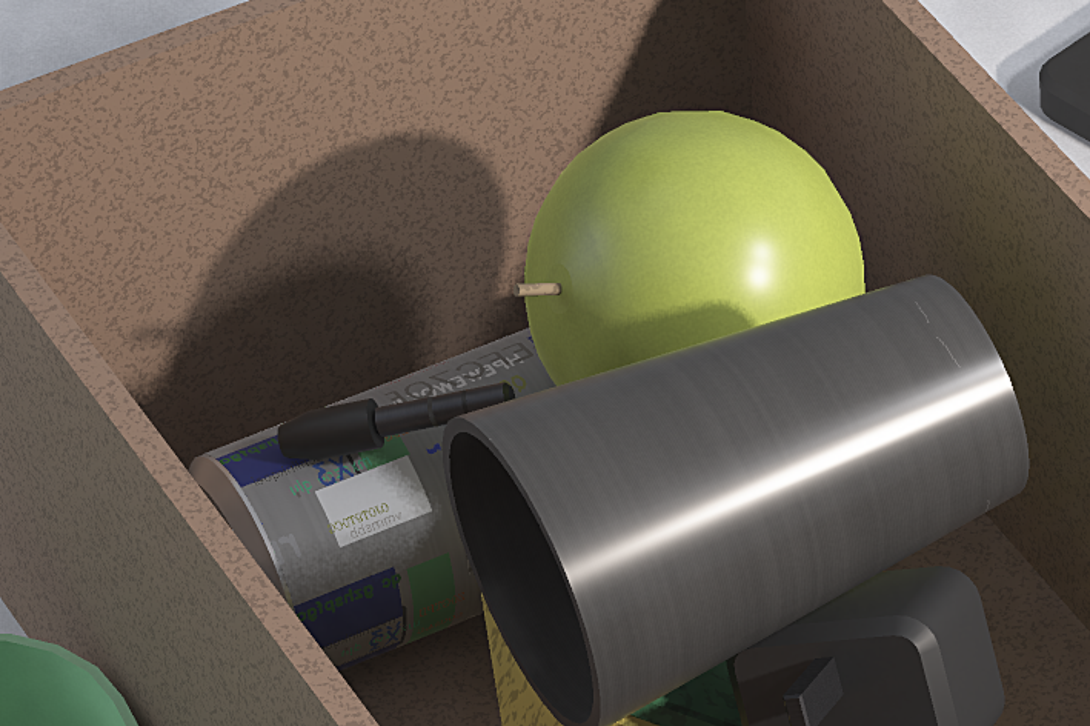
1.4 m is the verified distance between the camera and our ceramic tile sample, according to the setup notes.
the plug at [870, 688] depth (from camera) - 1.28 m
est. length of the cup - 0.11 m
